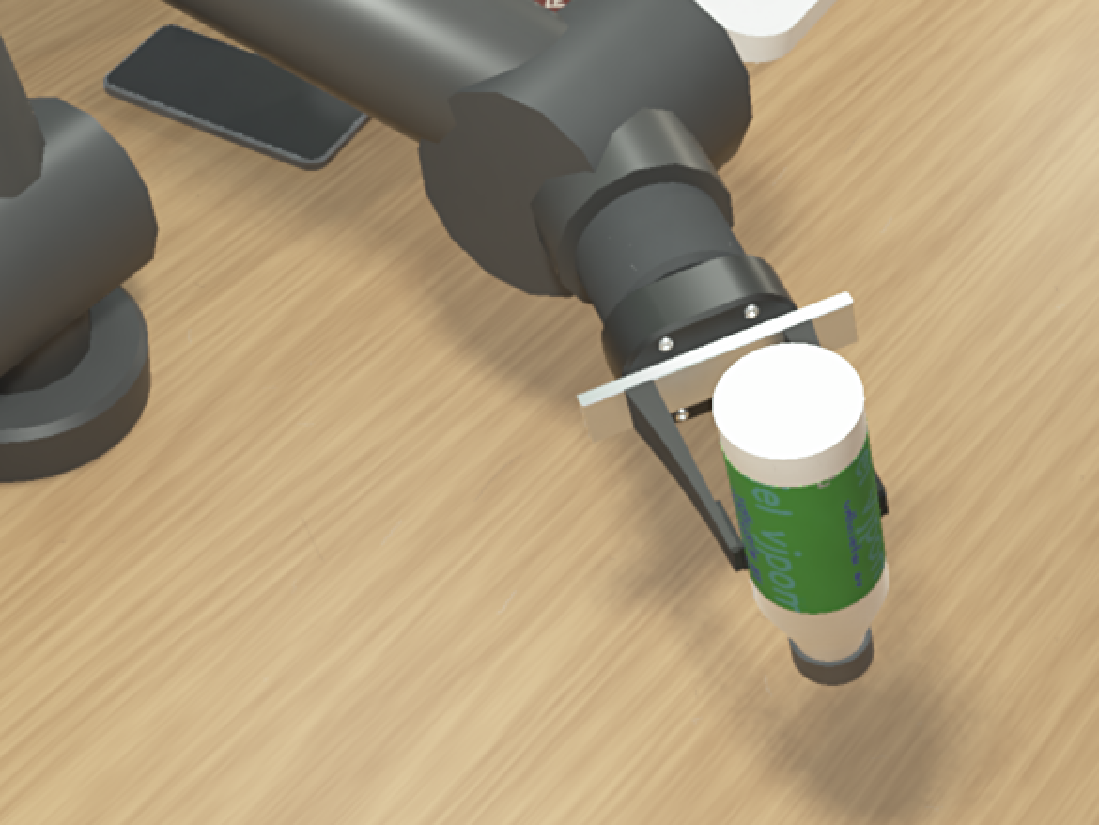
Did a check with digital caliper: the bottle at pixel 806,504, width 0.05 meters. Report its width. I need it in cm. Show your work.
True size ~ 5.0 cm (your figure)
There's nothing to calculate: the width is 5.0 cm.
